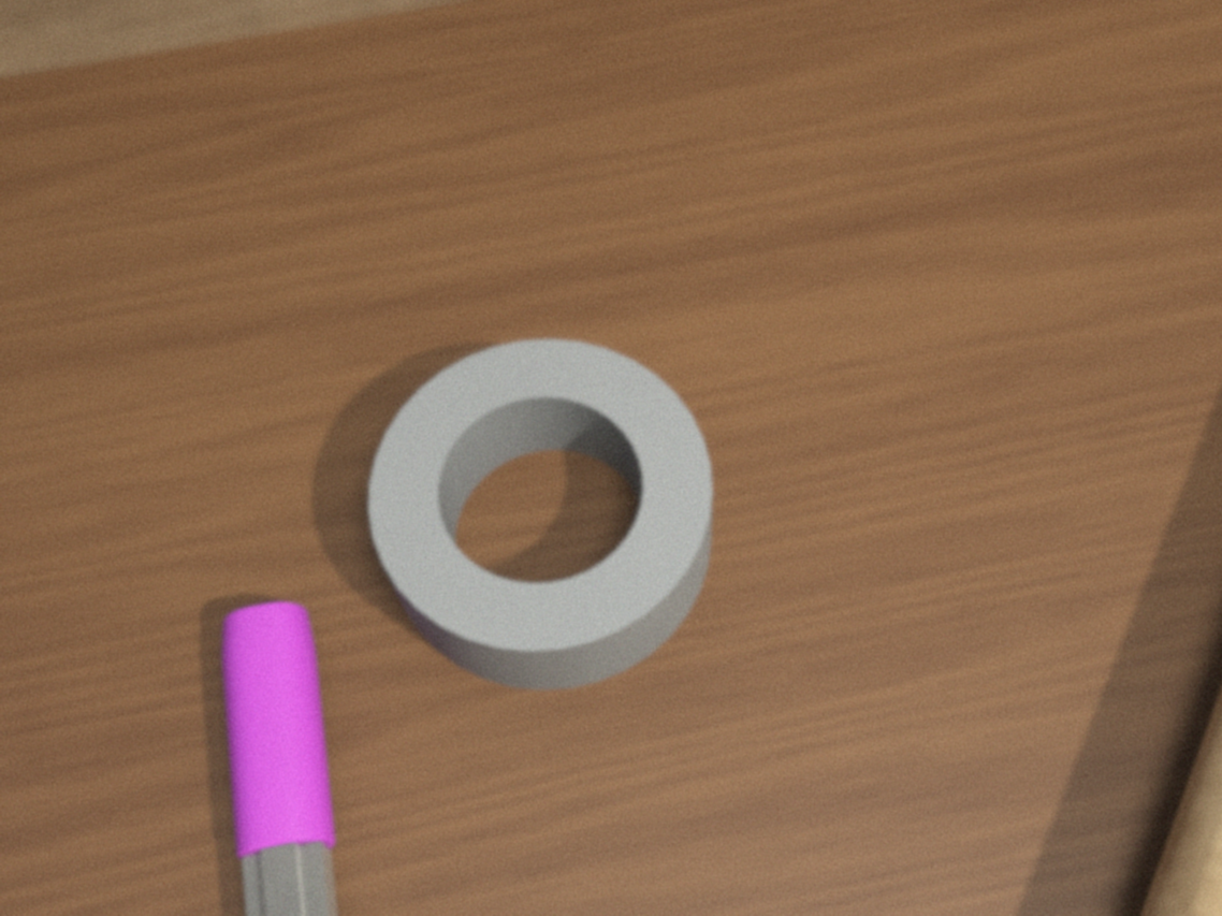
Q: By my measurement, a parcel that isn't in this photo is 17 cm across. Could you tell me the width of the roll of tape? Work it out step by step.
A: Depth ≈ 24.0 cm
Edge pixels: (369, 514), (711, 514)
Size in pixels = 711 - 369 = 342 px
Focal length ≈ 1550 px
True size = depth · size in pixels / focal length = 24.0 · 342 / 1550 = 5.3 cm
